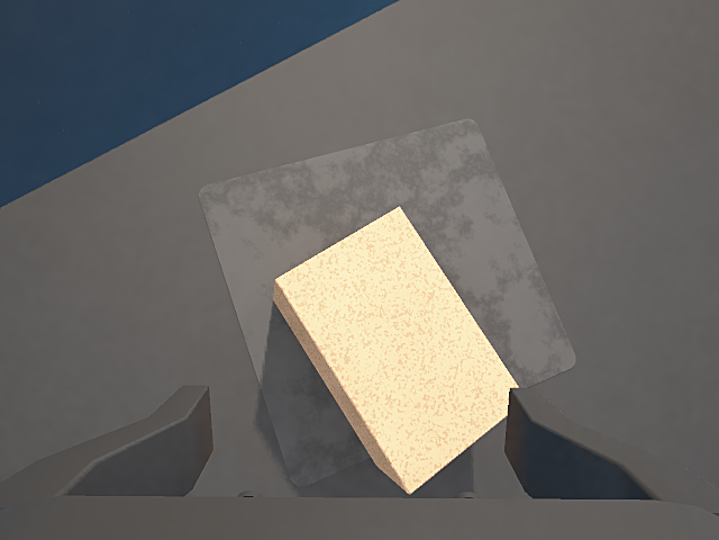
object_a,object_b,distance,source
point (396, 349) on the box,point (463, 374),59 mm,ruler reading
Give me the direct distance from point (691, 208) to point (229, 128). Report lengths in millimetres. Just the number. 579
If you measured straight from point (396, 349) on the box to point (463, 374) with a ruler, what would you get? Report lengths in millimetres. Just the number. 59
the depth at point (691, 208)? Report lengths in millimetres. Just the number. 588
